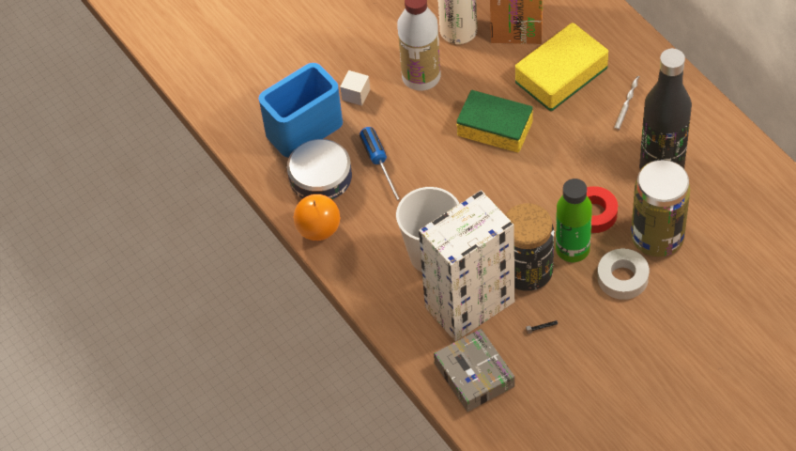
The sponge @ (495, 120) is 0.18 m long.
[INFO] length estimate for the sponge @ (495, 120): 0.18 m
